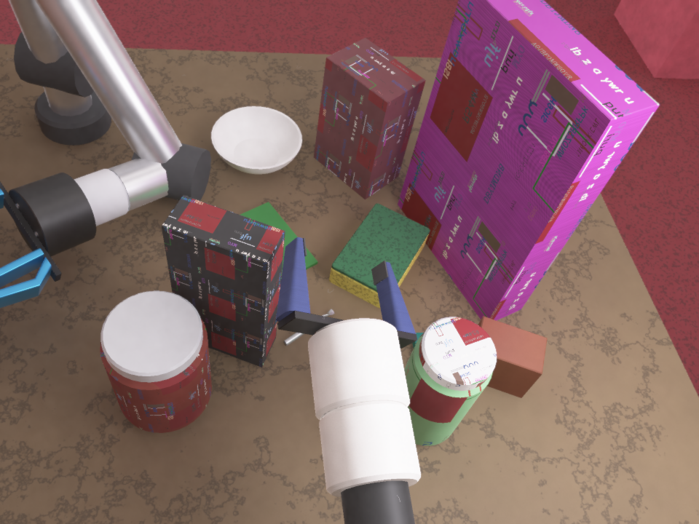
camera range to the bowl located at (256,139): 829 mm
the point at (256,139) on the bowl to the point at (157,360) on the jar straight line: 406 mm
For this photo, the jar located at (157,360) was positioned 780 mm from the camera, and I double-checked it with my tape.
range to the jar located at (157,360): 780 mm
